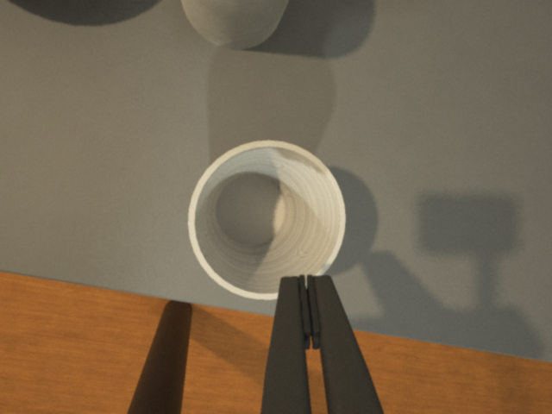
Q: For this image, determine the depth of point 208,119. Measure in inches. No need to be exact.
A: Approximately 10 in.
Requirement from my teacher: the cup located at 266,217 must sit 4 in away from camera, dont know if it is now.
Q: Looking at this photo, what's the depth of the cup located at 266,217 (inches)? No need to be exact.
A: Approximately 10 in.
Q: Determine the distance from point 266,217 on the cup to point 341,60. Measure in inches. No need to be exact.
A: Approximately 5 in.
